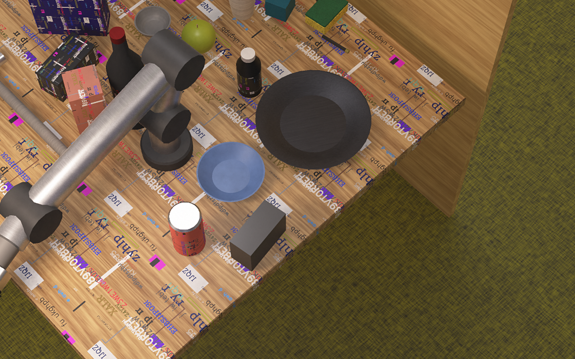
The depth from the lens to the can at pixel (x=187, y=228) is 2.1 metres.
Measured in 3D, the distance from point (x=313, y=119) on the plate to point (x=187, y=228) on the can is 0.4 metres.
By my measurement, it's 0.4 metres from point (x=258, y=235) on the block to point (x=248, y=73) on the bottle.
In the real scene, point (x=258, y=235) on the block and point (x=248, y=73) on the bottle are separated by 0.4 metres, point to point.
